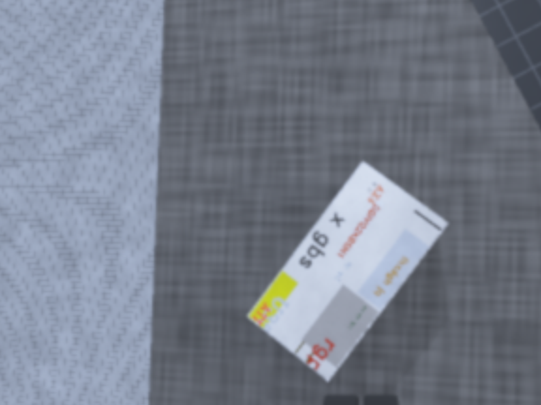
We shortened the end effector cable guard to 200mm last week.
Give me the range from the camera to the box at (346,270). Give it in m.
0.208 m.
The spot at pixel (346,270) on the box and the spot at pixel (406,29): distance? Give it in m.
0.169 m.
